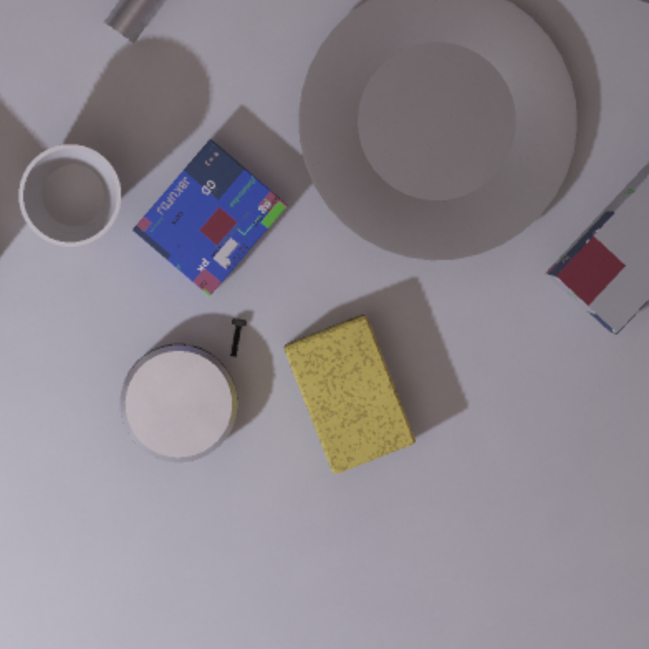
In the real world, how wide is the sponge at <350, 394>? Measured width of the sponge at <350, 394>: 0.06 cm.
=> Roughly 0.06 m. The 0.06 cm figure must have the wrong number or unit.
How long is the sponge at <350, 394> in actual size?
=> My estimate is 0.1 m.
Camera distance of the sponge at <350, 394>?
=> 2.76 m.
